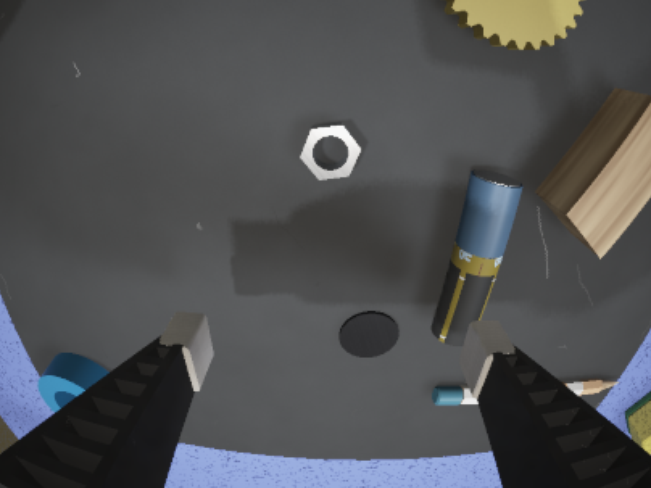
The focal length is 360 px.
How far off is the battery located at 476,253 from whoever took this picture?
I'd estimate 112 mm.

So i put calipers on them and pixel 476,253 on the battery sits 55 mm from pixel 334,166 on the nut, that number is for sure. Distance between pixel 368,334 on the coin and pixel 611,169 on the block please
115 mm

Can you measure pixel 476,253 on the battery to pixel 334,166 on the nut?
55 mm, going by the figure you gave.

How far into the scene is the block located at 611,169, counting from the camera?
It's 93 mm away.

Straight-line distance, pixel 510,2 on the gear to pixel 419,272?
Straight line: 103 mm.

